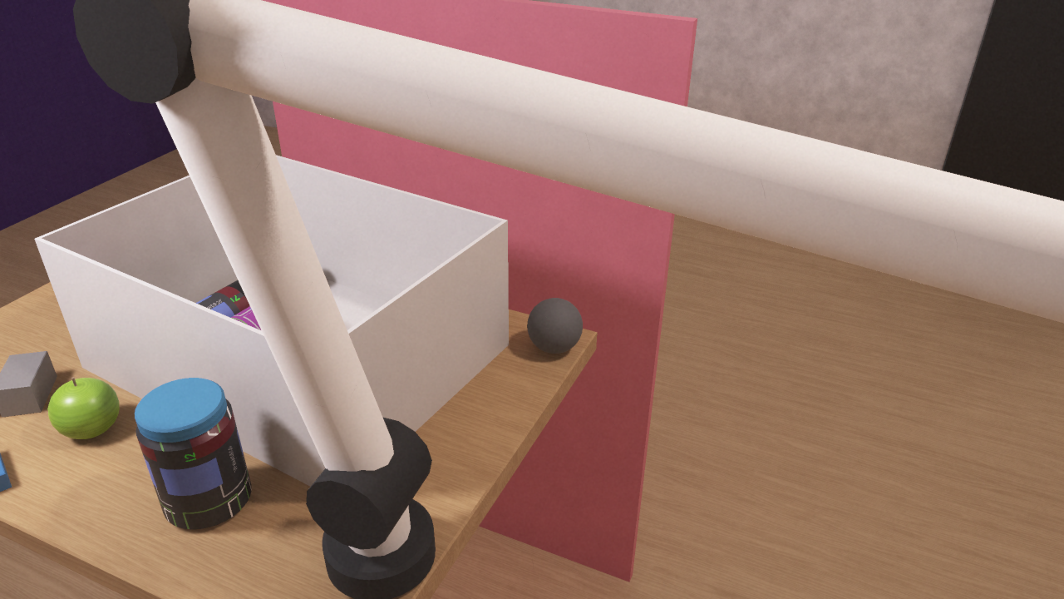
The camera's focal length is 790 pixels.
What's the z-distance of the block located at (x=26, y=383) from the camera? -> roughly 0.835 m
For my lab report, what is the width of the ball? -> roughly 0.064 m
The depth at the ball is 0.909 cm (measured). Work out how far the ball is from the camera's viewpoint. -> That 0.909 cm doesn't fit this picture. I'd estimate 0.909 m.
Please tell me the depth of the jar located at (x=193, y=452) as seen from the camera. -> roughly 0.667 m
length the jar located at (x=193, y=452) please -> roughly 0.135 m
